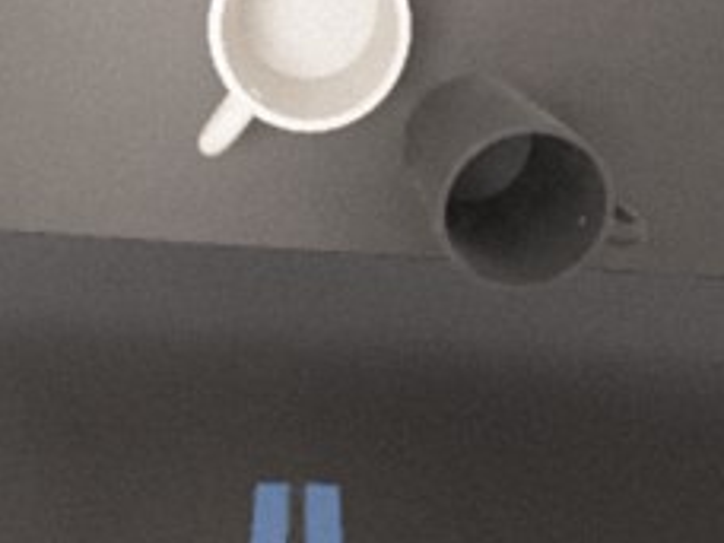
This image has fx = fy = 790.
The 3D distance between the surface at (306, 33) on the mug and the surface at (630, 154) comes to 7.2 in.
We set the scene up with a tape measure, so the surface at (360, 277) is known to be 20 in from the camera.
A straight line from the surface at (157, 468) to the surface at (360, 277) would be 8.8 in long.
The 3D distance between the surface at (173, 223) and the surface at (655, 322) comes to 11.5 in.
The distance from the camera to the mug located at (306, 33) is 15.1 in.
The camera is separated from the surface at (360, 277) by 20 in.
